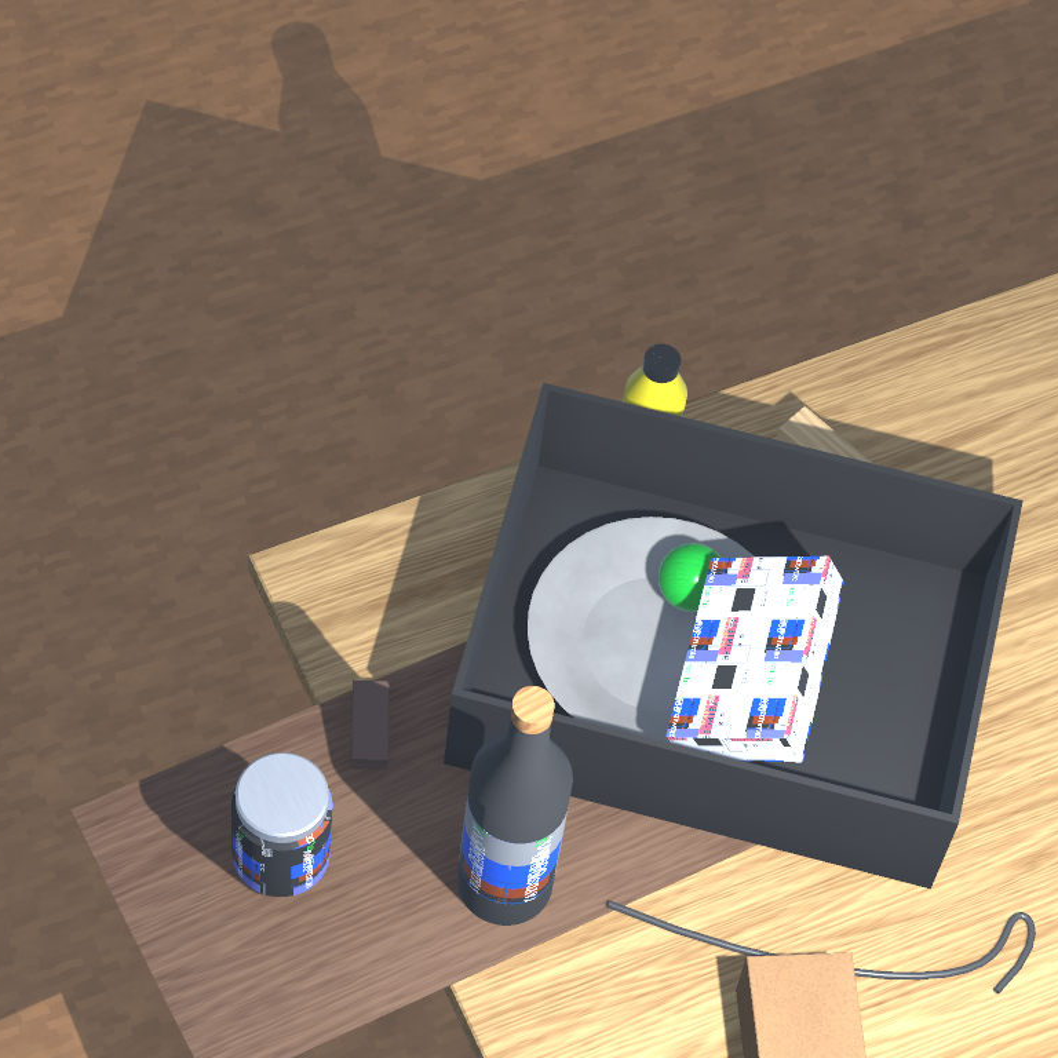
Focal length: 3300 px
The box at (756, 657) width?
Approximately 0.11 meters.
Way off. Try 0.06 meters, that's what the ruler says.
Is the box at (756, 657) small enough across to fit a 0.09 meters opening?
Yes.
